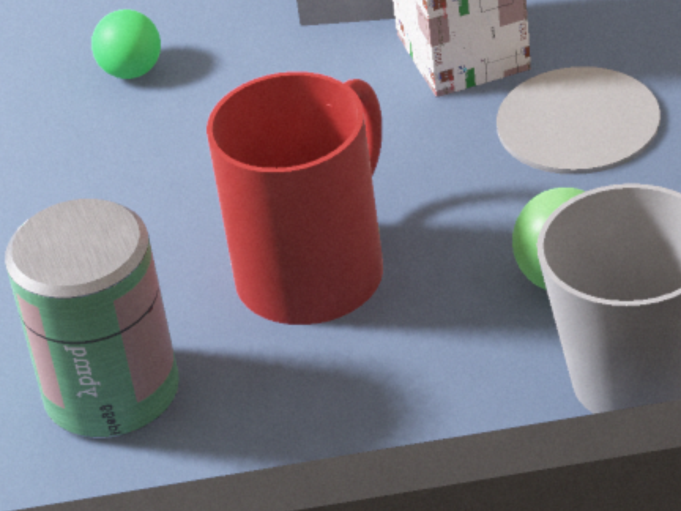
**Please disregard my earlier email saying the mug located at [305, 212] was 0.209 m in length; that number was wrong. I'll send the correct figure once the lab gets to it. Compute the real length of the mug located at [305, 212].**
0.137 m

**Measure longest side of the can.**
0.125 m

